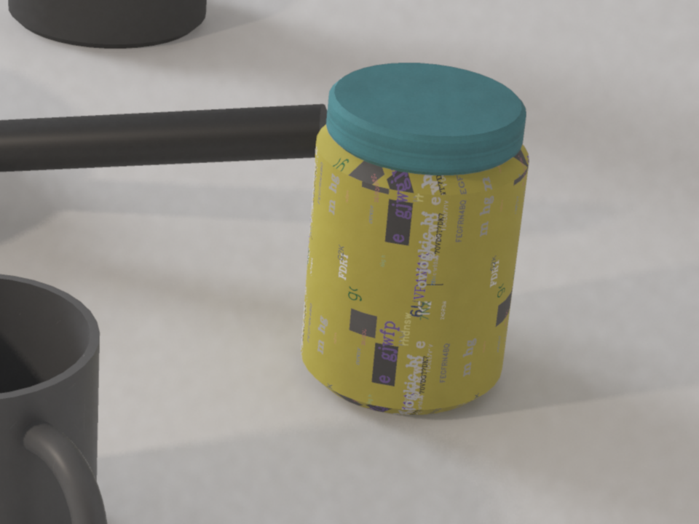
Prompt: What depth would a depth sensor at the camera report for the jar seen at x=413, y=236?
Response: 693mm.

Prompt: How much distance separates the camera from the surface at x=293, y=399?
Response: 737mm.

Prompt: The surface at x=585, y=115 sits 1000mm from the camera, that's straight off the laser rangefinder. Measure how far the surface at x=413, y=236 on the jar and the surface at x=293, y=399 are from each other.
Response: 86mm.

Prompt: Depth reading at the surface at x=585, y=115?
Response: 1000mm.

